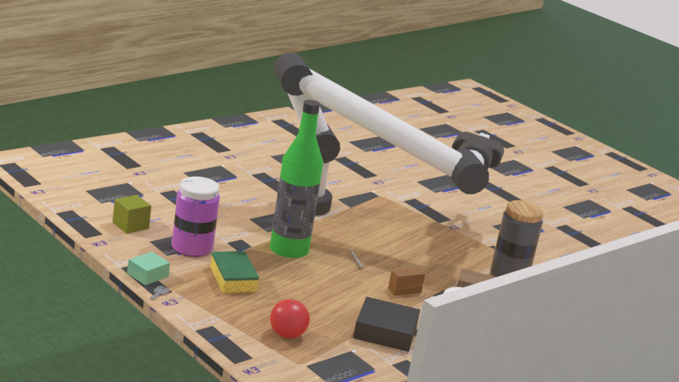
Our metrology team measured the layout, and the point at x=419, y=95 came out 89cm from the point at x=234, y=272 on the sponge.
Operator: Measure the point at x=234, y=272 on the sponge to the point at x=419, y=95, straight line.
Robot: The answer is 89cm.
